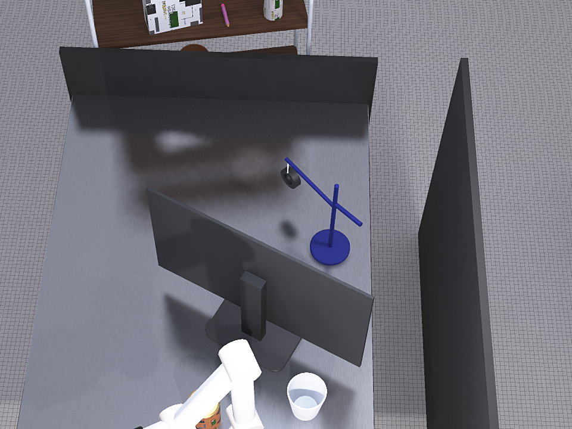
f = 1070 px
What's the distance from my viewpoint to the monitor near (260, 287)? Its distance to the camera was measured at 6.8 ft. 6.8 ft
